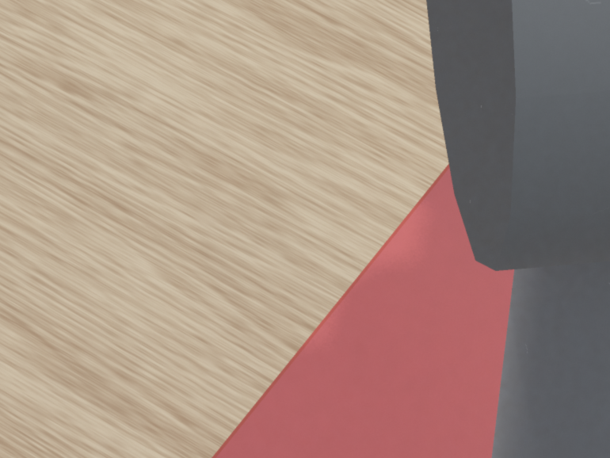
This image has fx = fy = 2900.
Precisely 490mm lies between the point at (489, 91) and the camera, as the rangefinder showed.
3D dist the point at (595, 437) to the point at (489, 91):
124mm
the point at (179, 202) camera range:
2068mm
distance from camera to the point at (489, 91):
490mm
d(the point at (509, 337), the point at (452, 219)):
586mm
